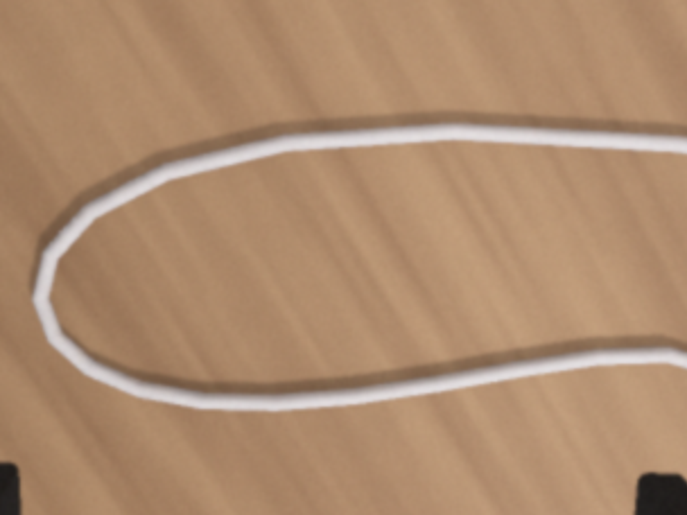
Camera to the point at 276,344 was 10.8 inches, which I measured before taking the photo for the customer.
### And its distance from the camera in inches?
10.8 inches, as you mentioned.

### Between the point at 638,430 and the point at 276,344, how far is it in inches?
It comes to 3.7 inches.

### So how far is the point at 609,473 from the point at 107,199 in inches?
Straight line: 5.7 inches.

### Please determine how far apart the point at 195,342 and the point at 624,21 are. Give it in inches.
It comes to 5.1 inches.

